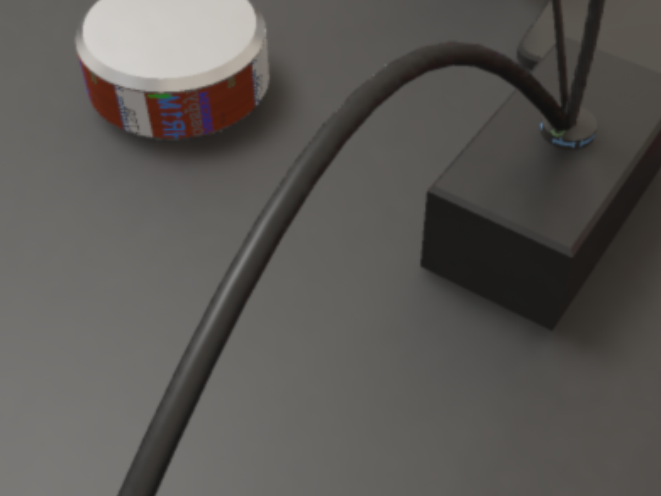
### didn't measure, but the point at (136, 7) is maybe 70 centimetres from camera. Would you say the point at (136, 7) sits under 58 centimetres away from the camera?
Yes.

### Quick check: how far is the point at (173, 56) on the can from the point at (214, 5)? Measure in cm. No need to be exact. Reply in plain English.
Measured in 3D, the distance from the point at (173, 56) on the can to the point at (214, 5) is 4 centimetres.

